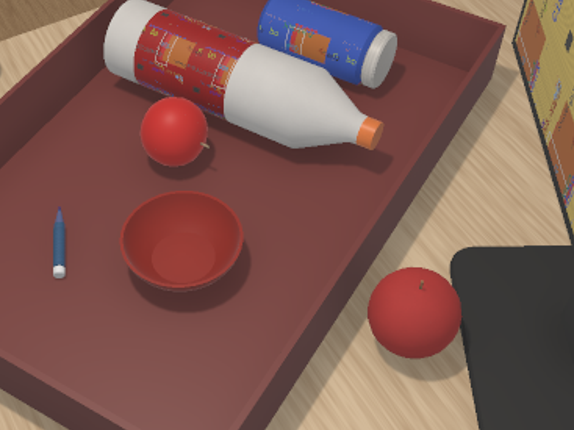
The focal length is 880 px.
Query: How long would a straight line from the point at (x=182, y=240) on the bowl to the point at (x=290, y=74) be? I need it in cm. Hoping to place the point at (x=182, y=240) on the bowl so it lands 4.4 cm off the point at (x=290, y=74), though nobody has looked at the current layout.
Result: Around 20 cm
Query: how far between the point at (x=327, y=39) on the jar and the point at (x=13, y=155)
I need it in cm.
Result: Around 36.4 cm
